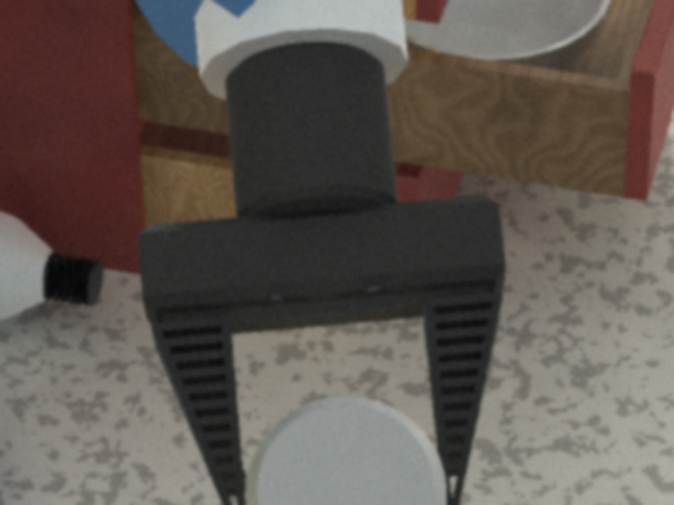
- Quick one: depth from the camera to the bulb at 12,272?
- I'd say 170 cm.
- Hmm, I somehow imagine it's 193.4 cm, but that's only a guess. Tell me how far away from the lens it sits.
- Estimated at 170 cm.
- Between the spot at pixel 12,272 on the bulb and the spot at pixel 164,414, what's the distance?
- 11 cm
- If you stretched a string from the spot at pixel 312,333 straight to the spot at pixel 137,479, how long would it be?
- Estimated: 13.8 cm.
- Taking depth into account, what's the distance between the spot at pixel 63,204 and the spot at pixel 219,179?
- About 8.8 cm.
